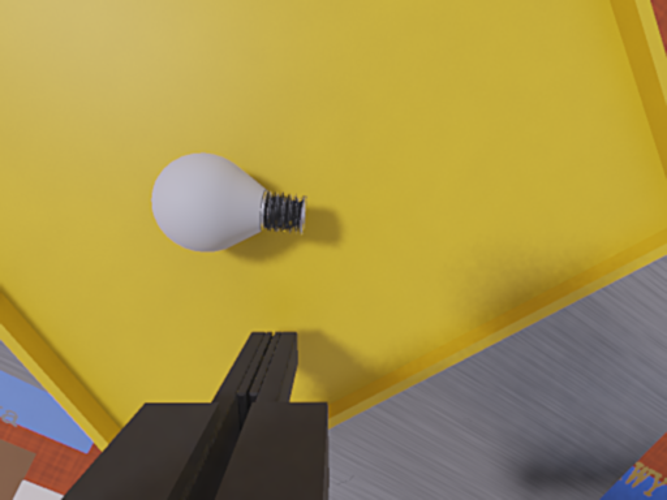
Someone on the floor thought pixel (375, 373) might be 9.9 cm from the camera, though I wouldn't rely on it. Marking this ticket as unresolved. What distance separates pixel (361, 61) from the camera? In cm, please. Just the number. 10.5
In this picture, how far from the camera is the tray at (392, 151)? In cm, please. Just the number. 11.1
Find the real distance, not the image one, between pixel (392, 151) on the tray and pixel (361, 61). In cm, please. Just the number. 2.8
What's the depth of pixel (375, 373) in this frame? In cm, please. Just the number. 13
